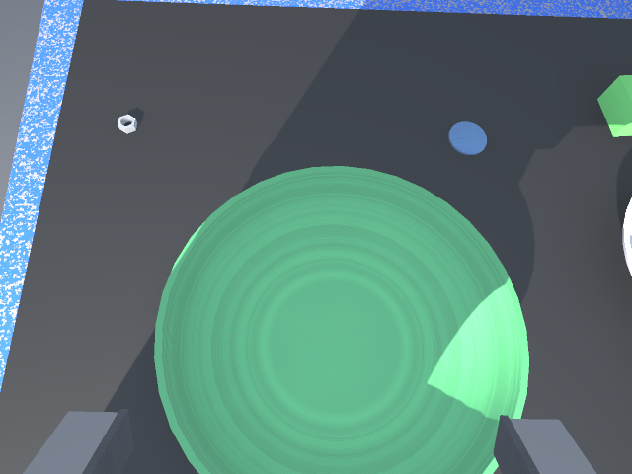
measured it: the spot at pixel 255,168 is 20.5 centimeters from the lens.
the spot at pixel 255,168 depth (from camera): 20.5 centimeters.
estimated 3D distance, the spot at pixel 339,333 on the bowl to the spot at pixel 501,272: 6.2 centimeters.
